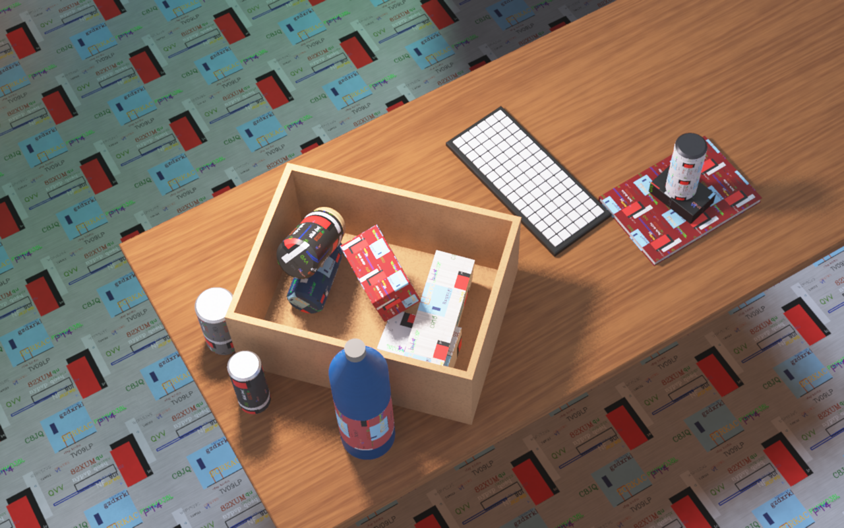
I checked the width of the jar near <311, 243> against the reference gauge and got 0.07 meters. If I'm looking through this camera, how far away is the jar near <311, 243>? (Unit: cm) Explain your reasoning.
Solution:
True size = 7.0 cm (from the question)
Edge pixels: (295, 228), (327, 257)
Apparent size = sqrt((327 - 295)**2 + (257 - 228)**2) = 43 px
Focal length ~ 1390 px
Distance from the camera = focal length * true size / apparent size = 1390 * 7.0 / 43 = 226.3 cm
